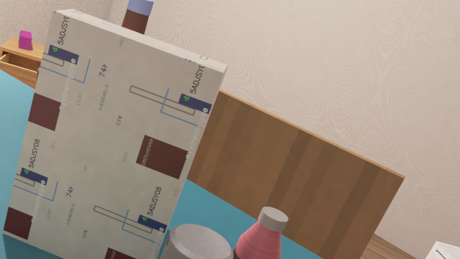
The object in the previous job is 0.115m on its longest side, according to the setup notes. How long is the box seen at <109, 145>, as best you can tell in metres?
About 0.276m.
